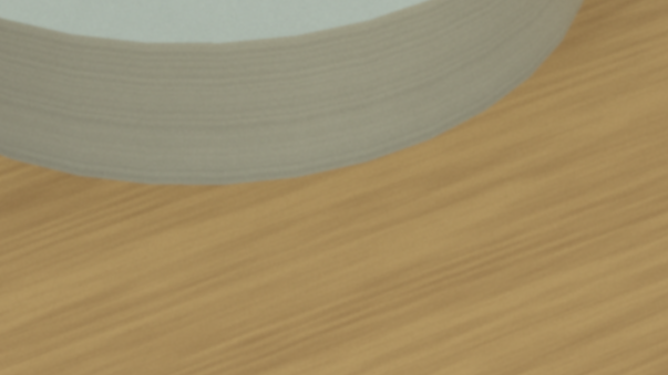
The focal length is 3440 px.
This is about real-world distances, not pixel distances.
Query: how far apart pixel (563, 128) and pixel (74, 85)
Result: 0.069 m.
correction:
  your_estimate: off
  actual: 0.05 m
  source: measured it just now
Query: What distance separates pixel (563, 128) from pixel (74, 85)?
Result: 0.05 m.
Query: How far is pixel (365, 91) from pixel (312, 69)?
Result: 0.007 m.
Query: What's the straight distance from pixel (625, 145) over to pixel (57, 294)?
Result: 0.06 m.
